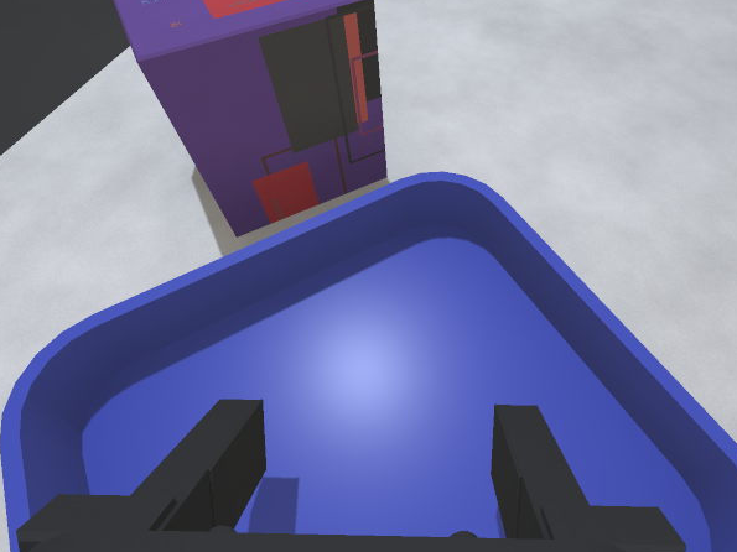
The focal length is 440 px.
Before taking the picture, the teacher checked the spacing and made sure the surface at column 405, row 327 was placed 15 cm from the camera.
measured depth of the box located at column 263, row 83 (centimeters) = 14
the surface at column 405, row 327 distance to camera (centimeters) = 15
